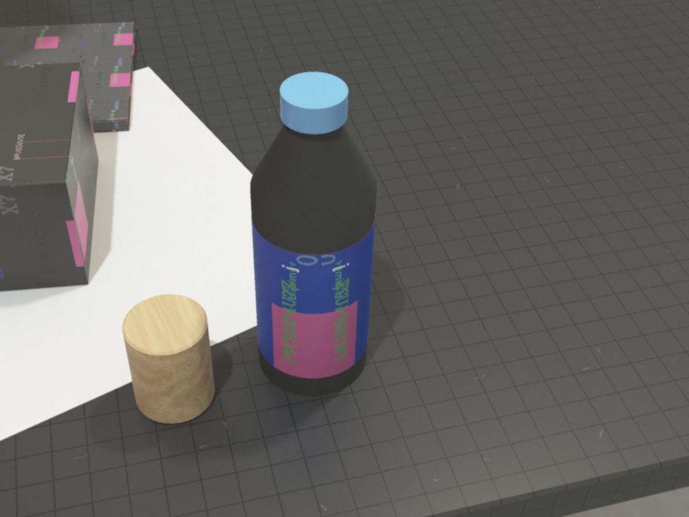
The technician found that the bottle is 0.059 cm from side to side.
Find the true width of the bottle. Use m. It looks closer to 0.059 m, so I'd double-check that 0.059 cm.
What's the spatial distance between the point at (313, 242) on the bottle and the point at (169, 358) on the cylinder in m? 0.093 m.
